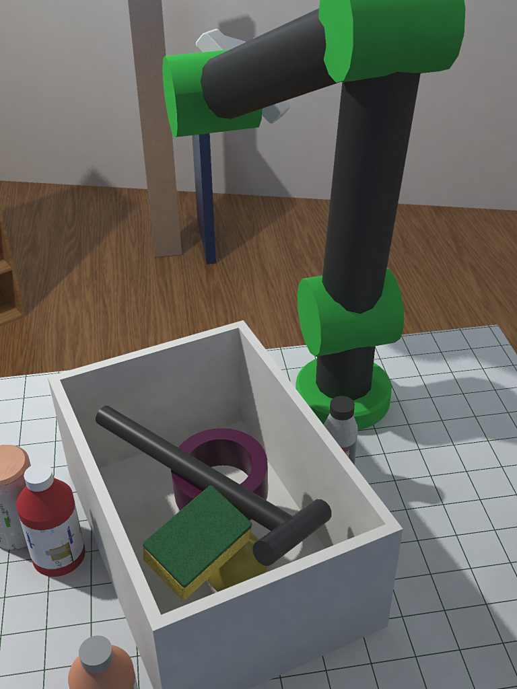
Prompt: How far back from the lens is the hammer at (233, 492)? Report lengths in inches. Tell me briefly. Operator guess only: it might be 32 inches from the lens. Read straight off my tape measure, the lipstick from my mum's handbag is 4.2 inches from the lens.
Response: The depth of the hammer at (233, 492) is 34.6 inches.

